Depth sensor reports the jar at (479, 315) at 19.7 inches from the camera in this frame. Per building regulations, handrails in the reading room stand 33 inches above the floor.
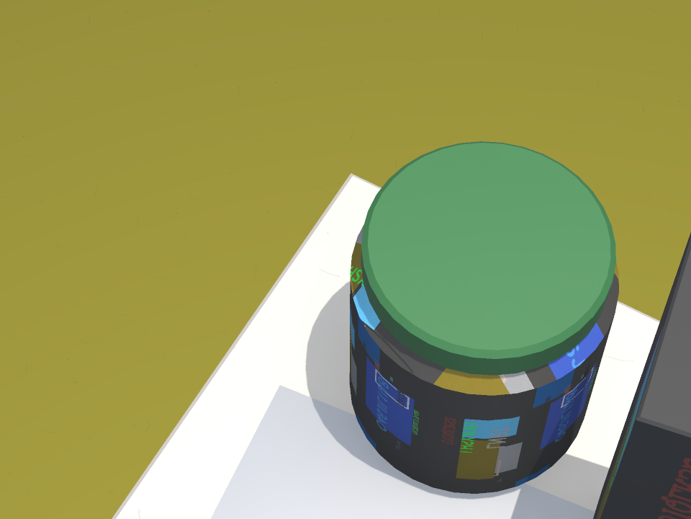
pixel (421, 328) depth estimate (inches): 19.6
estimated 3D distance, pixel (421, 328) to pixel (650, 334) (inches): 6
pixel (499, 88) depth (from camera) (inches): 62
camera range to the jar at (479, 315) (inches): 19.7
